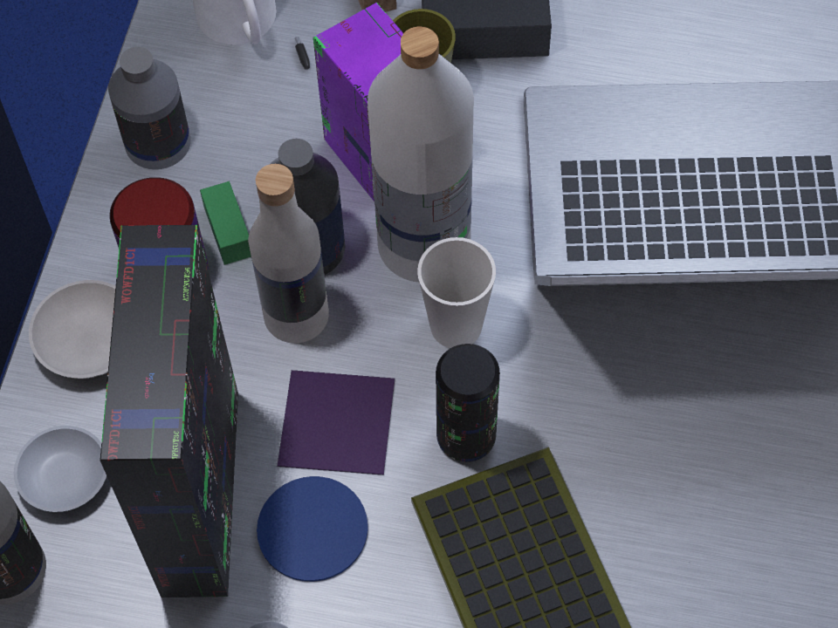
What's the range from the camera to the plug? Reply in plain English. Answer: The plug is at a depth of 1.73 metres.
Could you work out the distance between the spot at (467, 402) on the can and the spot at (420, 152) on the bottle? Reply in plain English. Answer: A straight line from the spot at (467, 402) on the can to the spot at (420, 152) on the bottle would be 0.21 metres long.
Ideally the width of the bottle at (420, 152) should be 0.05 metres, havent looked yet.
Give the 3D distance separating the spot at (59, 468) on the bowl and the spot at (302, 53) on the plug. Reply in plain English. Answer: The segment joining the spot at (59, 468) on the bowl and the spot at (302, 53) on the plug has a length of 0.49 metres.
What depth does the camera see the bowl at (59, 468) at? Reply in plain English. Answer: The bowl at (59, 468) is at a depth of 1.52 metres.
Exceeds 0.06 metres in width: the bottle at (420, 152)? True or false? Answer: True.
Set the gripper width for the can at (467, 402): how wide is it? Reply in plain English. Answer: The span of the can at (467, 402) from edge to edge is 0.05 metres.
